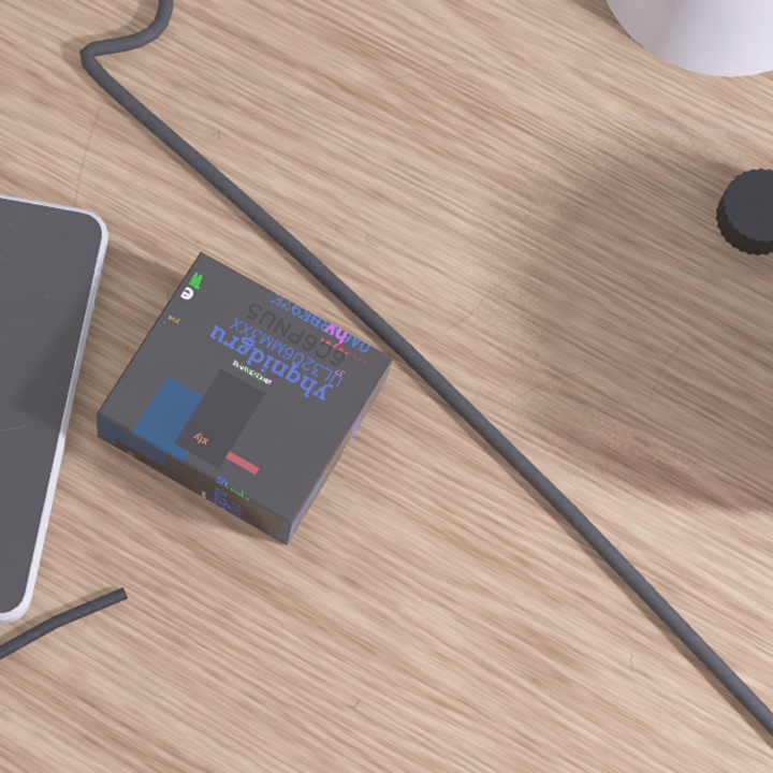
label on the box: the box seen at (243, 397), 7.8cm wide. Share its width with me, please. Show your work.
Actual size ≈ 7.8 cm, as given
Answer: 7.8 cm
